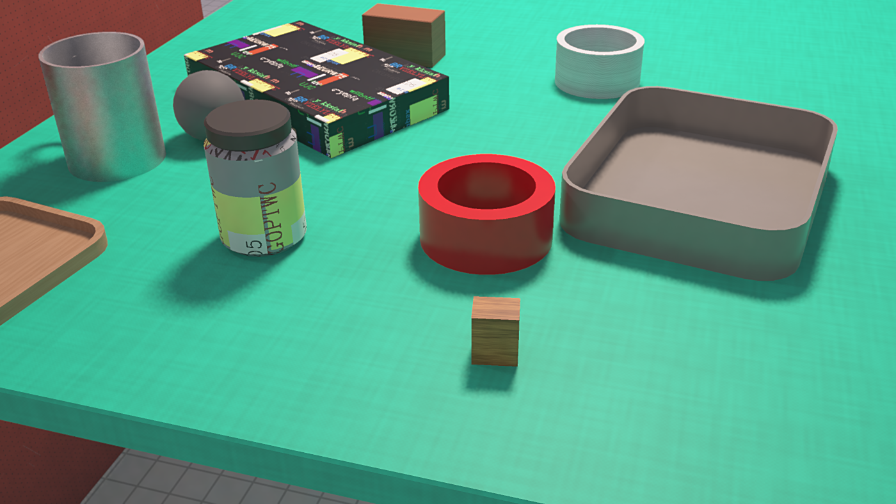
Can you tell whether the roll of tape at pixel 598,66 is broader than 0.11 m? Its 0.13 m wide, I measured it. Yes
